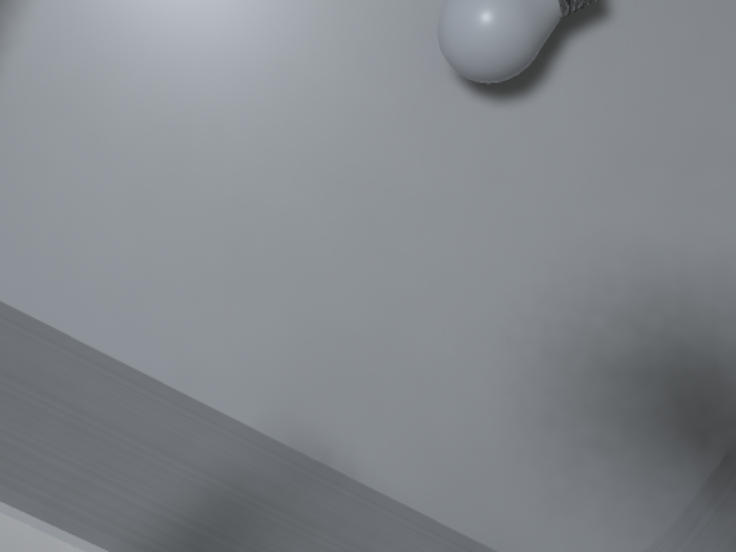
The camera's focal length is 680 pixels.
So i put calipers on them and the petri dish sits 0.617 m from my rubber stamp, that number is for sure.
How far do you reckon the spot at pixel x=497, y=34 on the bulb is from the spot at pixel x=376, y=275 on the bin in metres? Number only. 0.072
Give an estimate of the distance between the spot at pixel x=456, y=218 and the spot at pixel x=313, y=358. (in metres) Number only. 0.057
